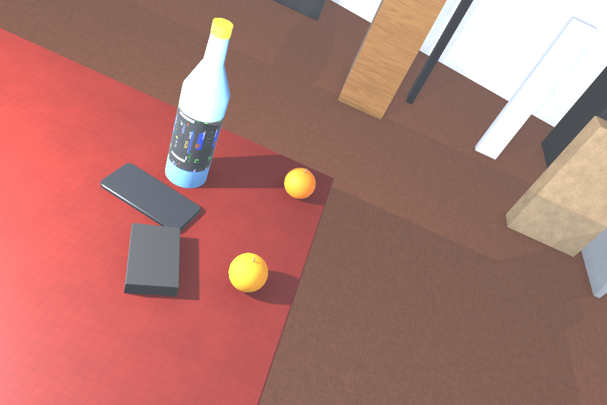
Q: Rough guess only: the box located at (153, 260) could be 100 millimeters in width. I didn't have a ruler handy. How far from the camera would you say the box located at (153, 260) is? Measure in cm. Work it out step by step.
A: True size ≈ 7.2 cm
Edges: (128, 257), (179, 263)
Size in pixels = √((179 - 128)² + (263 - 257)²) = 51 px
Focal length ≈ 490 px
Depth = focal length · true size / size in pixels = 490 · 7.2 / 51 = 69.2 cm
